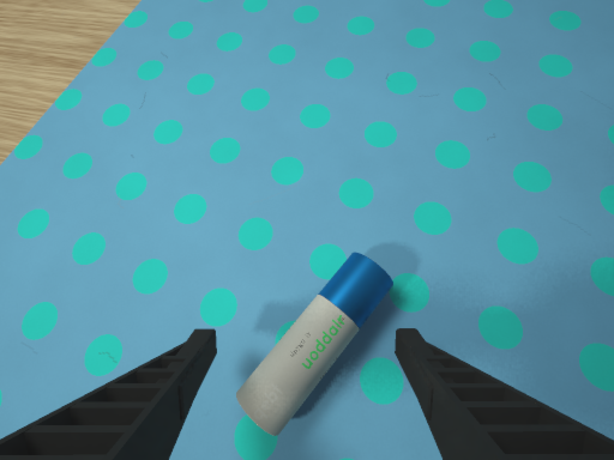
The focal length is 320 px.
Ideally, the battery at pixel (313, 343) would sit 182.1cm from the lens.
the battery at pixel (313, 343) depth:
11.4cm
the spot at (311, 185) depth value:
16.2cm
